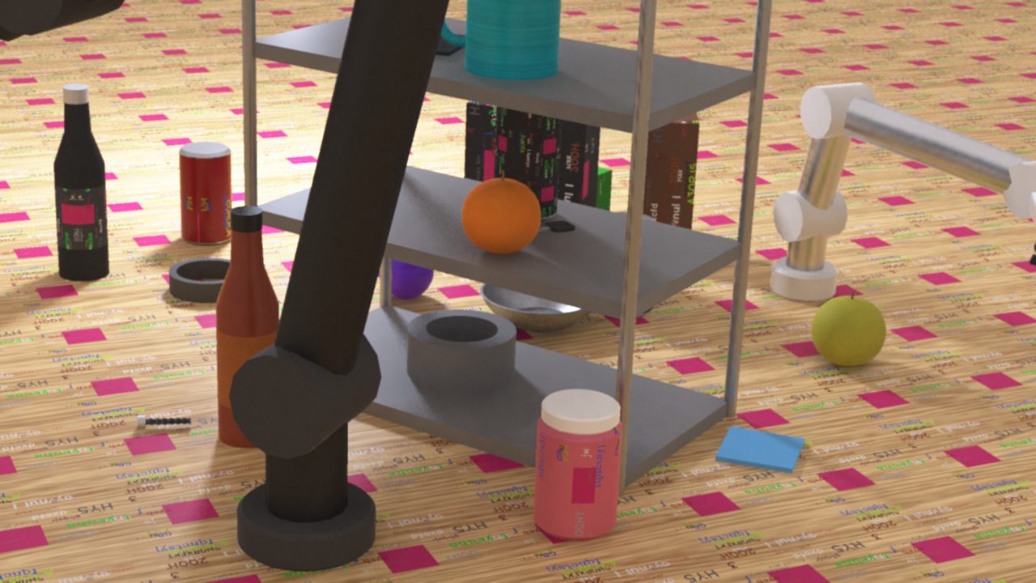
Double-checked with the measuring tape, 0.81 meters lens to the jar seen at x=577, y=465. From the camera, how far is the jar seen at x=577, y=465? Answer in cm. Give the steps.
Distance ≈ 81.0 cm (given)
Answer: 81.0 cm
